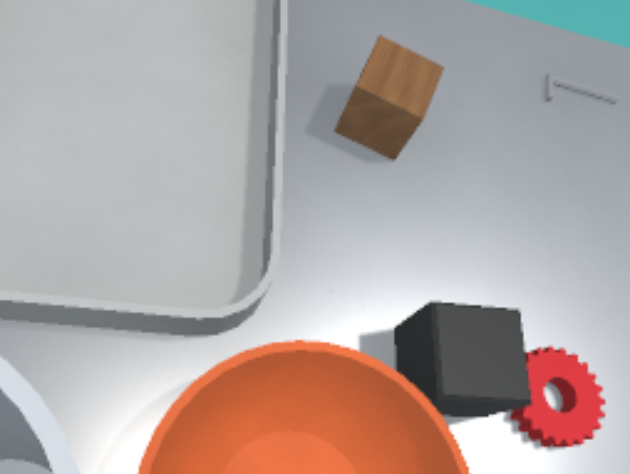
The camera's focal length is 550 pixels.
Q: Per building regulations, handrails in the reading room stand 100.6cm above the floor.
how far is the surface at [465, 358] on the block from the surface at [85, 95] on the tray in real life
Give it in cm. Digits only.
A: 16.7
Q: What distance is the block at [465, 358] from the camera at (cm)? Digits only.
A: 17.4
